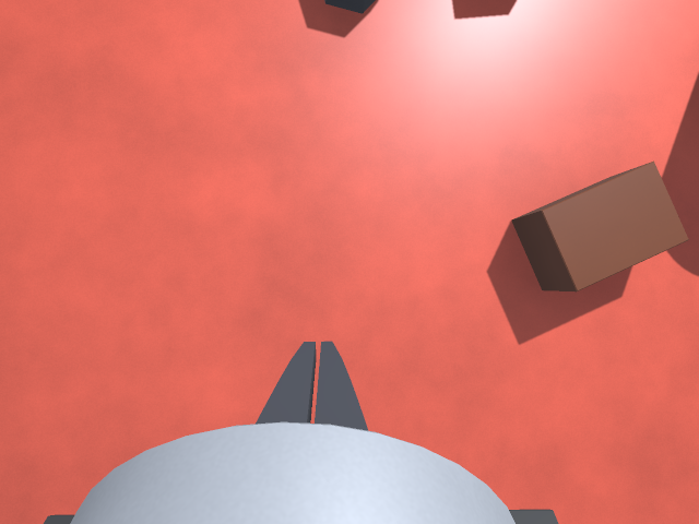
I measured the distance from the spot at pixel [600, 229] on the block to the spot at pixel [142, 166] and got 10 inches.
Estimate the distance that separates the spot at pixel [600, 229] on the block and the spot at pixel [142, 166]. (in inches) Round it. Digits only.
10
